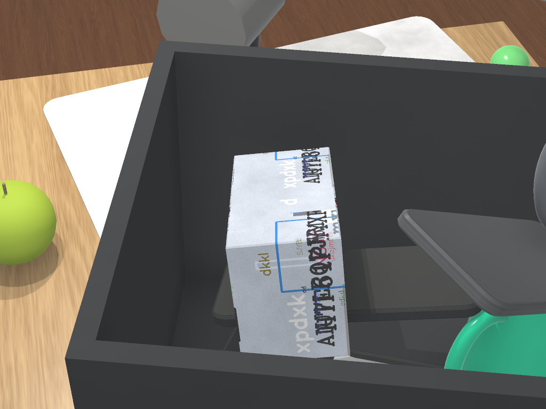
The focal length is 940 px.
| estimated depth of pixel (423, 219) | 18.8 inches |
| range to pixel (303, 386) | 16.7 inches |
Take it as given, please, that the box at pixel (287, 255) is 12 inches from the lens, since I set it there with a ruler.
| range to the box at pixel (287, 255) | 12 inches |
